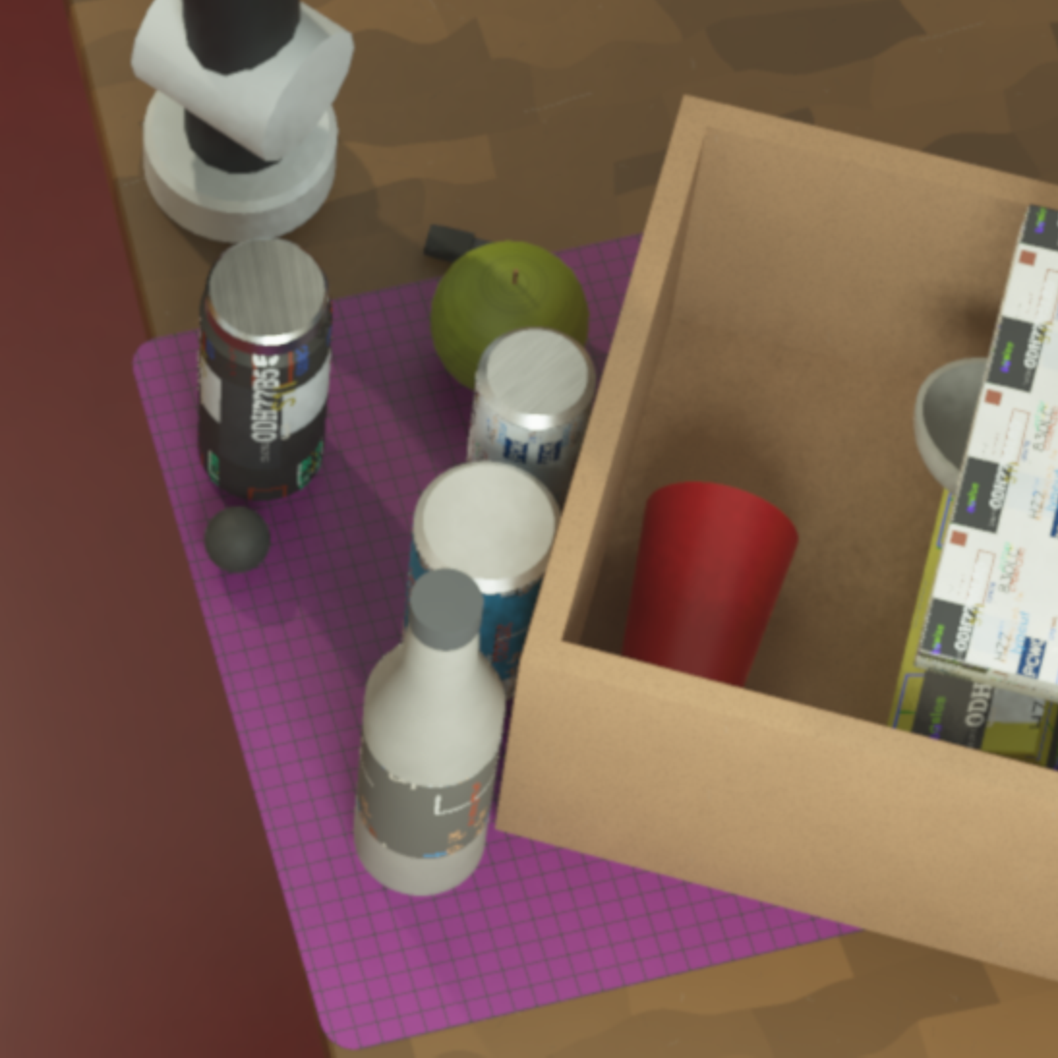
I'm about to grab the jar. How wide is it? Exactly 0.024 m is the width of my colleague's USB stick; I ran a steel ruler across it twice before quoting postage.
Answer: 0.06 m
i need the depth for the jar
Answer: 2.04 m
